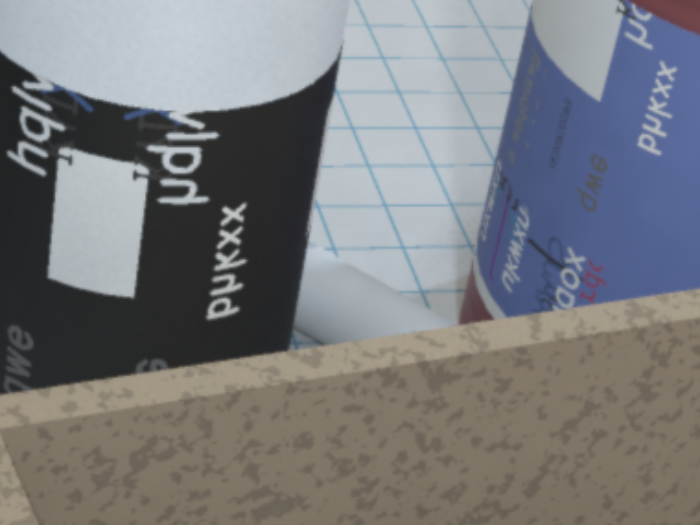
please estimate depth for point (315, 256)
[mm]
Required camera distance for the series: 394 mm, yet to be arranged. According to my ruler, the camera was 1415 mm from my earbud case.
364 mm
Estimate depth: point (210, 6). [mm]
256 mm
